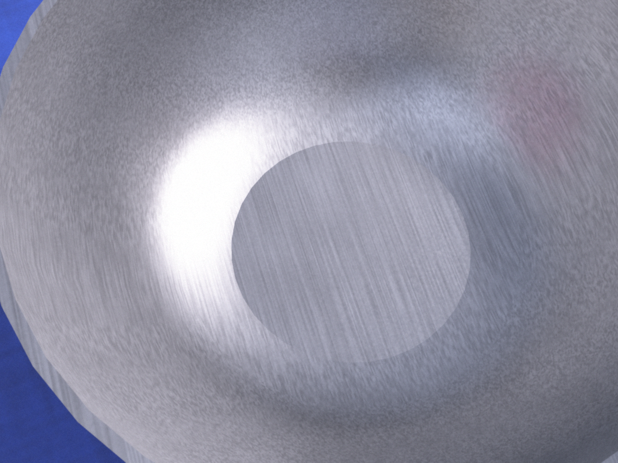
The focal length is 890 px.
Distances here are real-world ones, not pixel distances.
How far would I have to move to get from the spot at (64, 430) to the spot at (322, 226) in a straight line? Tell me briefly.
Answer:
Close to 9 centimeters.
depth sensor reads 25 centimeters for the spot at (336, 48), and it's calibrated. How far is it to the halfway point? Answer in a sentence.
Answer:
That would be 12.5 centimeters.
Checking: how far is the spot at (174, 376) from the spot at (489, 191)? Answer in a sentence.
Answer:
It comes to 10 centimeters.
